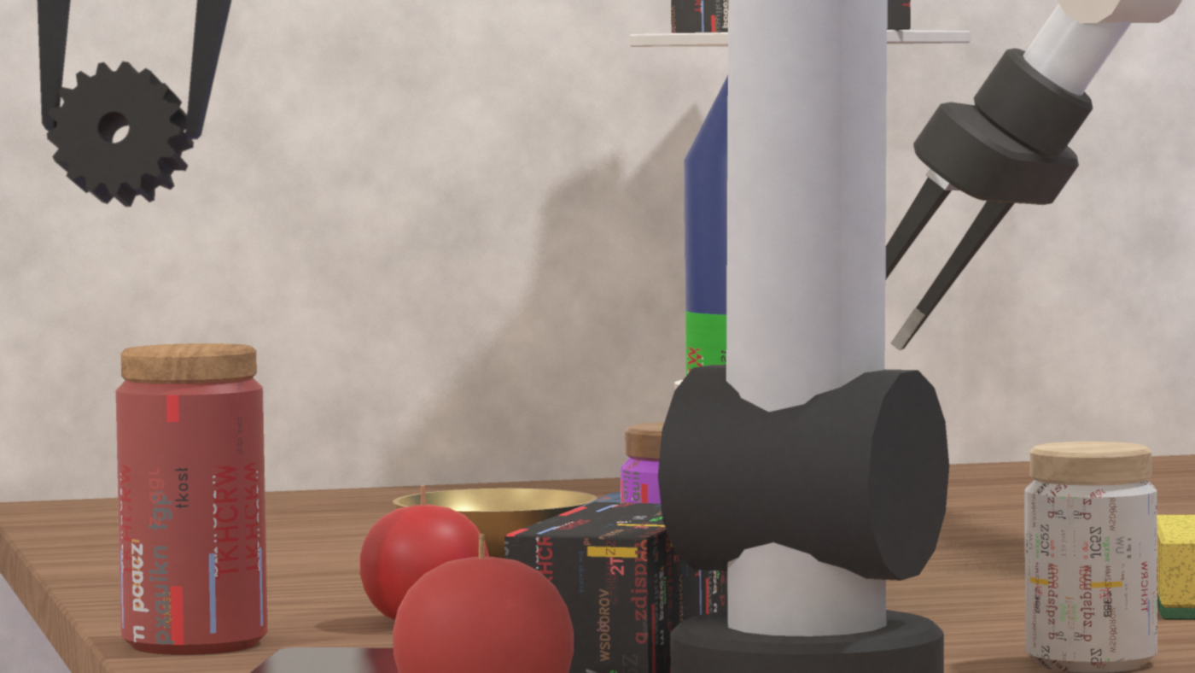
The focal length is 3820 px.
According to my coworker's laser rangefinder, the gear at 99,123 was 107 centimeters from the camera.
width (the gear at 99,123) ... 4 centimeters
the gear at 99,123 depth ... 107 centimeters
